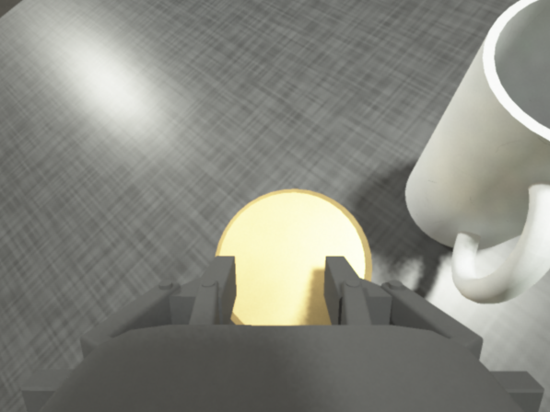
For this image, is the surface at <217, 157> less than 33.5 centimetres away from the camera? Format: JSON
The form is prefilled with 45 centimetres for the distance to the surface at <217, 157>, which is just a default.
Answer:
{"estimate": true}
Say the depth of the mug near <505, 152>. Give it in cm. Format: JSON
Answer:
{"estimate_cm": 9.5}
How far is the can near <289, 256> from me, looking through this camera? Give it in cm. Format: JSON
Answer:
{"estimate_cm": 15.7}
